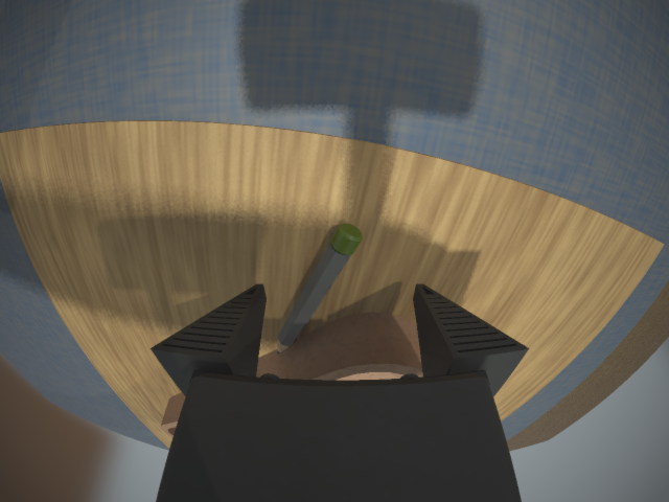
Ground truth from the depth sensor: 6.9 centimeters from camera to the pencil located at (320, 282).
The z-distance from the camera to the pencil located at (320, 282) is 6.9 centimeters.
